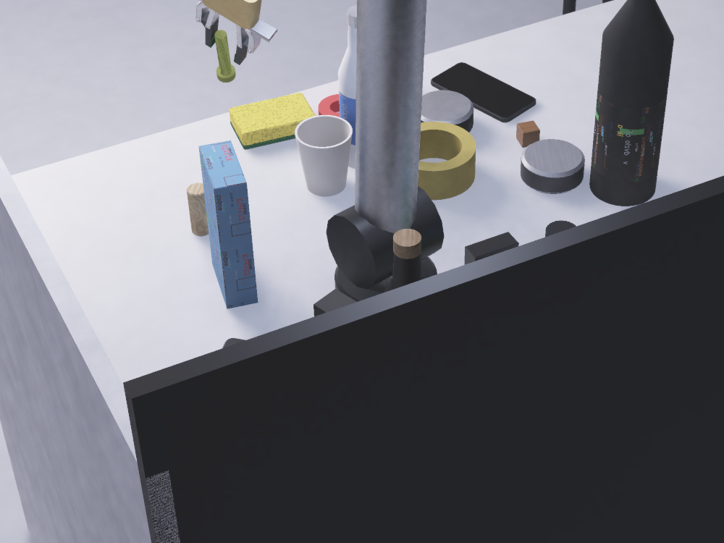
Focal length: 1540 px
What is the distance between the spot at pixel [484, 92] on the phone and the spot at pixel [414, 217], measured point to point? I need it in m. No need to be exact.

Close to 0.5 metres.

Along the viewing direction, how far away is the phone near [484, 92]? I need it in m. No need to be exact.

Roughly 2.2 metres from the viewpoint.

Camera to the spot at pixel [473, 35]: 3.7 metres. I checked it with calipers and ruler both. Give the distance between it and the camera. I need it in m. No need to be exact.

3.7 metres, going by the figure you gave.

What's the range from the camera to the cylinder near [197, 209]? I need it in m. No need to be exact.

Depth: 2 metres.

